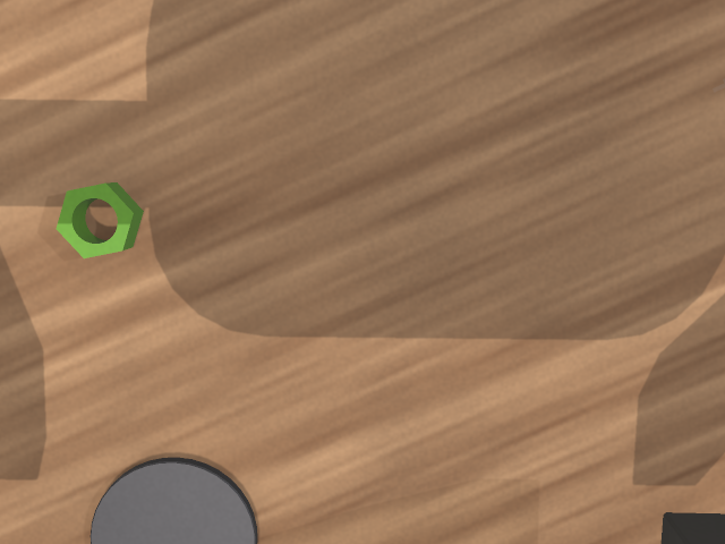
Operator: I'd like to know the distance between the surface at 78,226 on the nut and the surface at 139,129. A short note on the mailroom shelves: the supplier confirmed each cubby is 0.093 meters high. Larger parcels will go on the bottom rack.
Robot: About 0.016 meters apart.
